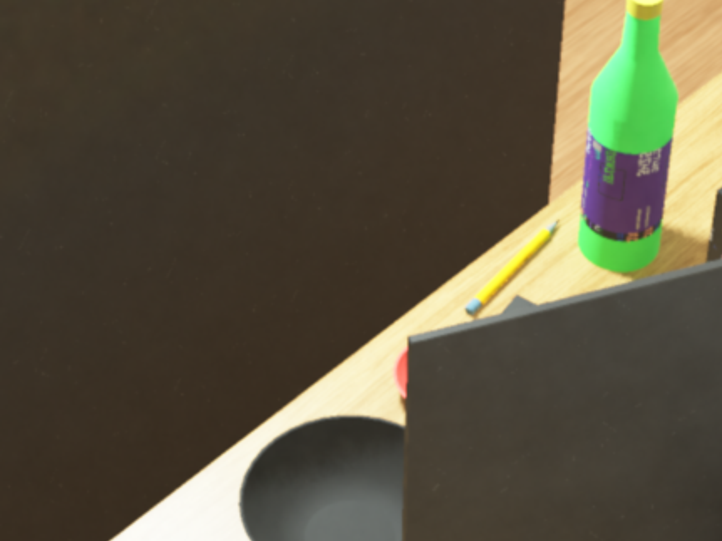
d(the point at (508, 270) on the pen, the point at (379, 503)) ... 0.9 feet.
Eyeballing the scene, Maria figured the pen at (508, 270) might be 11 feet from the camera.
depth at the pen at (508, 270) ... 7.6 feet.
